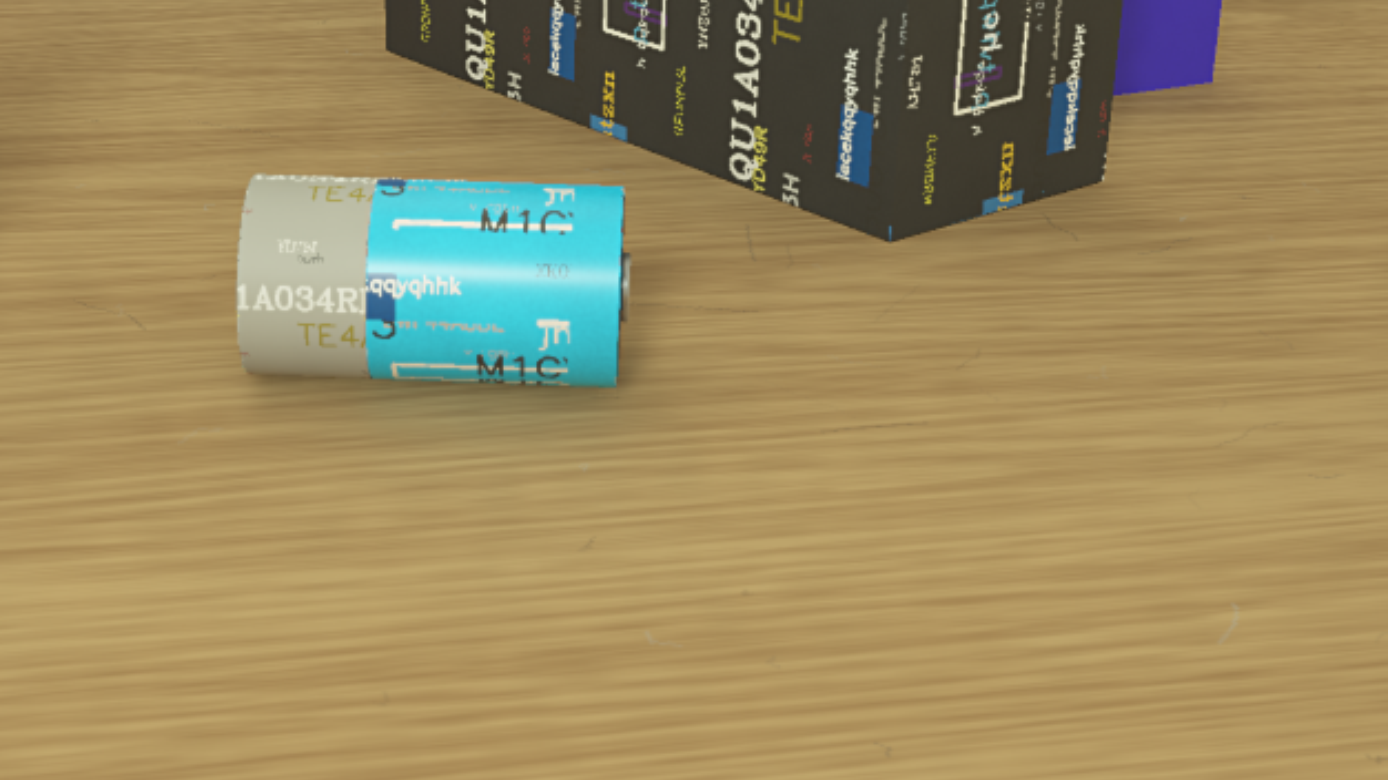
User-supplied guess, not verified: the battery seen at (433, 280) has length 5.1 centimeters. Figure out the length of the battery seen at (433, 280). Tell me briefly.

Maybe 6.2 centimeters.

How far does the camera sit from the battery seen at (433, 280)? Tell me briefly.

39.4 centimeters, roughly.

